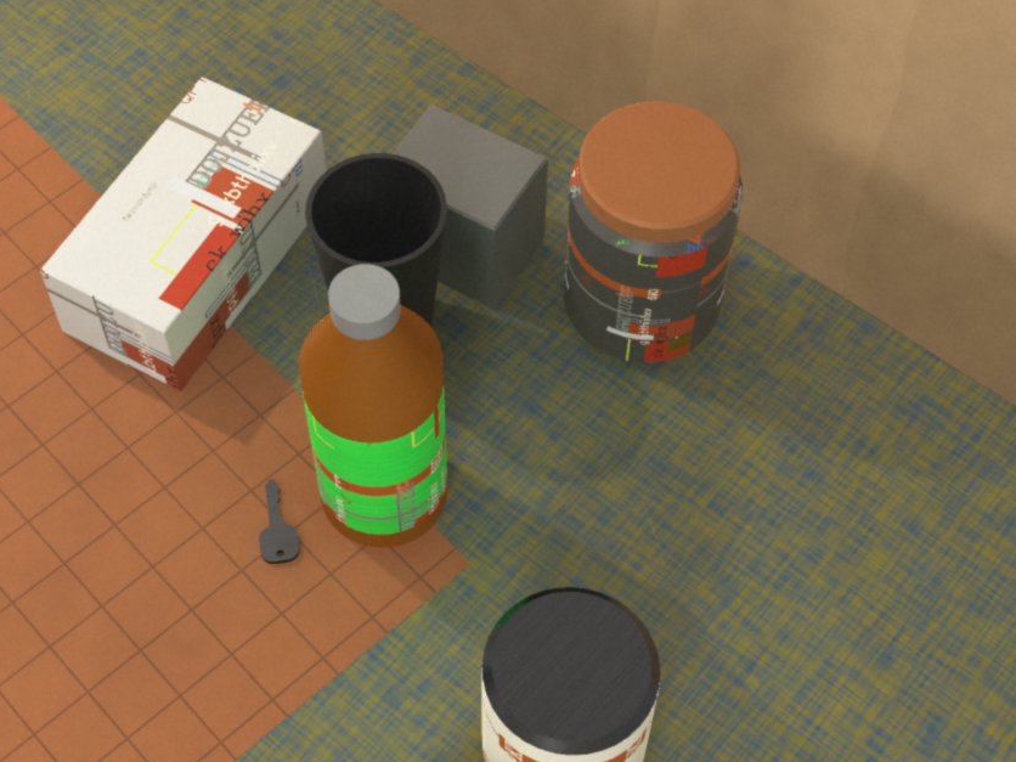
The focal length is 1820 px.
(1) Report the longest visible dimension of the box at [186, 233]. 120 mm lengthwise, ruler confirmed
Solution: It's 120 mm.
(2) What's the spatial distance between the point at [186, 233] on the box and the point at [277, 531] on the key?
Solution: 122 mm
